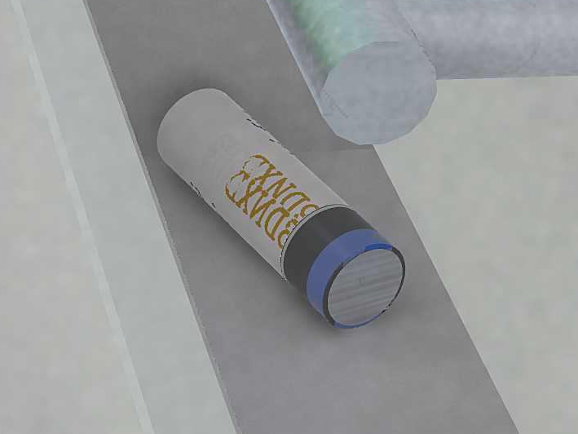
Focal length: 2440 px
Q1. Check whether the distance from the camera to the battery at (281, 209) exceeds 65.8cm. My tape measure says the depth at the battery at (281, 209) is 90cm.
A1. Yes.

